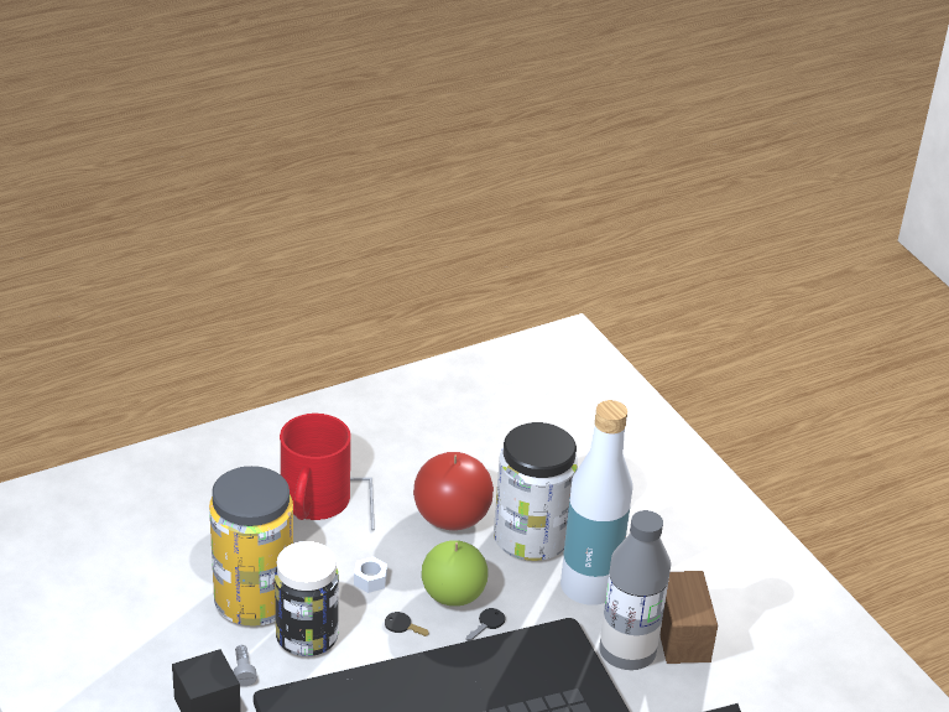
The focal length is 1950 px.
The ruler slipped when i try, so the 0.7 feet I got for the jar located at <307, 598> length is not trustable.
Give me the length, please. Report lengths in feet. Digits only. 0.4
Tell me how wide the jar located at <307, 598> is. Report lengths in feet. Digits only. 0.2
